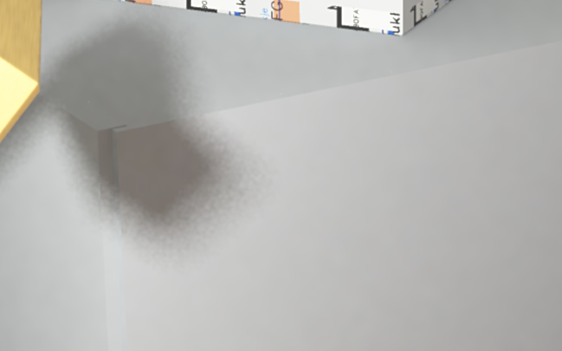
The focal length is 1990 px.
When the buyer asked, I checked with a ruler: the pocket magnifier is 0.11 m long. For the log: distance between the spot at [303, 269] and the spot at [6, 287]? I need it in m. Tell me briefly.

About 0.13 m.

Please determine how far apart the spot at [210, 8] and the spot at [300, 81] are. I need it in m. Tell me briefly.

Estimated: 0.1 m.

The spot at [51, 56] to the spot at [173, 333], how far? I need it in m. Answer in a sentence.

I get 0.12 m.

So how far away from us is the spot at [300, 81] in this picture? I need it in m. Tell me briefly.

Somewhere near 0.73 m.

